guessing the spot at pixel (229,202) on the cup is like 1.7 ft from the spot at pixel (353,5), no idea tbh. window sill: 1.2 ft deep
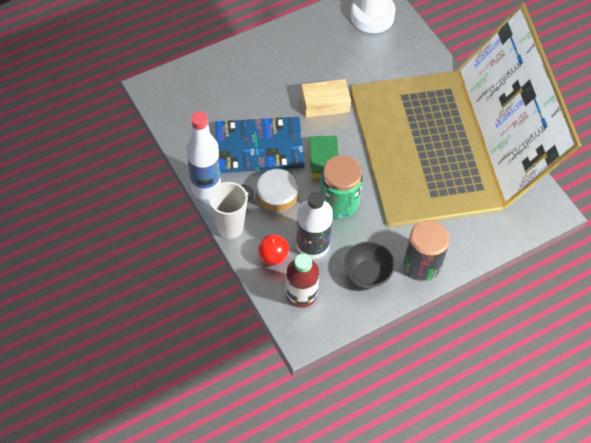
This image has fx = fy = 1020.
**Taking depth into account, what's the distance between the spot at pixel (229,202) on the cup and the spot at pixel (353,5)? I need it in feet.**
1.9

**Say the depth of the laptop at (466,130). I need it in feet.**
7

